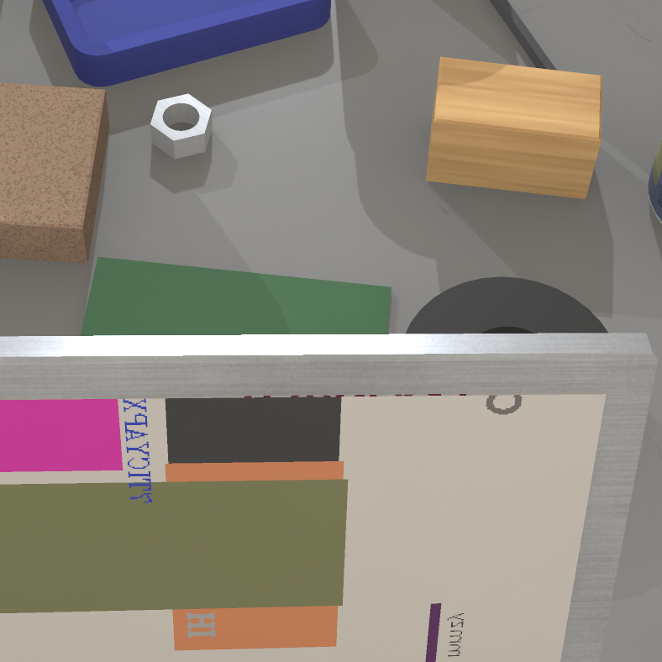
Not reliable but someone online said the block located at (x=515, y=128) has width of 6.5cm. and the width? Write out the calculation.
Distance from the camera: about 54.2 cm
Edges: (432, 118), (601, 138)
Size in pixels = sqrt((601 - 432)^2 + (138 - 118)^2) = 170 px
Focal length: about 1610 px
Physical size = distance from the camera * size in pixels / focal length = 54.2 * 170 / 1610 = 5.7 cm
